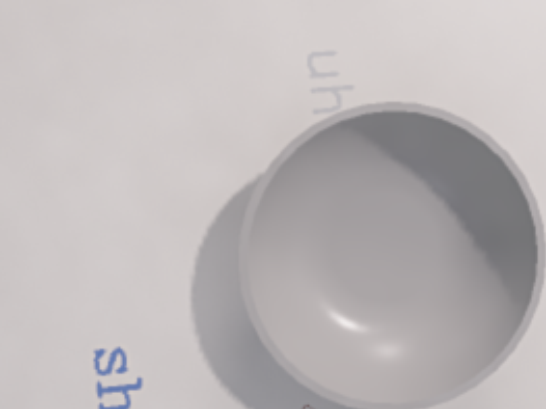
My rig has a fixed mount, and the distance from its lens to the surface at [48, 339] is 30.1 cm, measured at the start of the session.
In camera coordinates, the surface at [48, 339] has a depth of 30.1 cm.
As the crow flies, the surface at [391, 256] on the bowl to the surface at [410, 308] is 2.6 cm.
